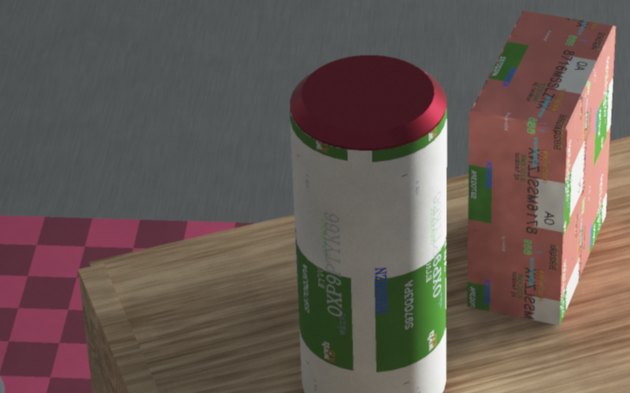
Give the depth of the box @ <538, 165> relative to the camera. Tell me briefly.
Looks like 86.3 cm.
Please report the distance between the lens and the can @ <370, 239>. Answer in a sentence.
I'd estimate 80.5 cm.
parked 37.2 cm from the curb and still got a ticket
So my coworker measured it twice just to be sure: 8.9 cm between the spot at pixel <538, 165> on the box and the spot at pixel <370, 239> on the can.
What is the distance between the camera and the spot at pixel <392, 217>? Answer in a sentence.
That's 79.9 cm.
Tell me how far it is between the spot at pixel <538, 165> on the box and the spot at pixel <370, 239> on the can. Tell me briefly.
Based on your figure, 8.9 cm.
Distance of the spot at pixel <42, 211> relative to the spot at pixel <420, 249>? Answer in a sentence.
I get 253.9 cm.
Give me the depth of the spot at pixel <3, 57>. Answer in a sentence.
The camera is 362.7 cm from the spot at pixel <3, 57>.
